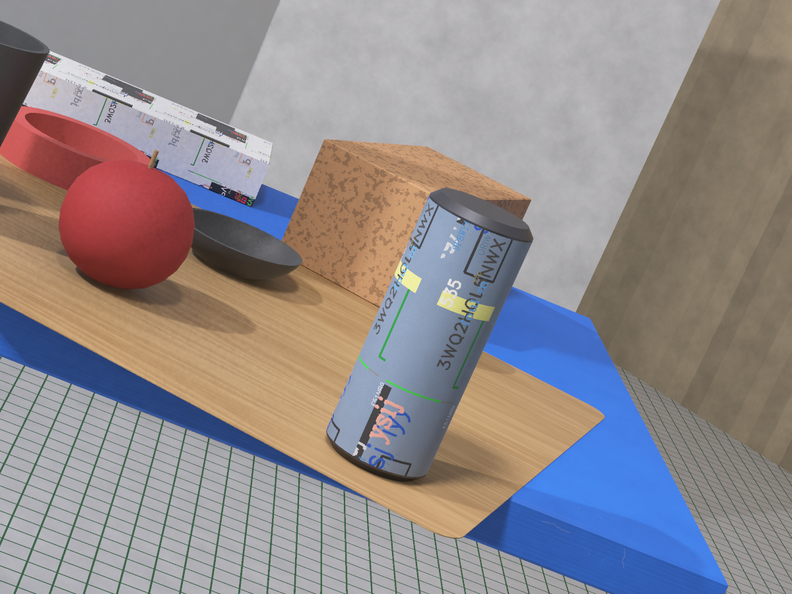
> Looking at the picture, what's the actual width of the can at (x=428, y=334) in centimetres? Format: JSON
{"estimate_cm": 5.2}
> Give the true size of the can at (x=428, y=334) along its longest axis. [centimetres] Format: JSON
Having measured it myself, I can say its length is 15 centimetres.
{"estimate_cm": 15}
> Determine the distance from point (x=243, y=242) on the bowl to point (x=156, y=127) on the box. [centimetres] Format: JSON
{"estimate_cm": 19.3}
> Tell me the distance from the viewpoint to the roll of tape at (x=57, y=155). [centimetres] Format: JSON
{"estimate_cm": 124.4}
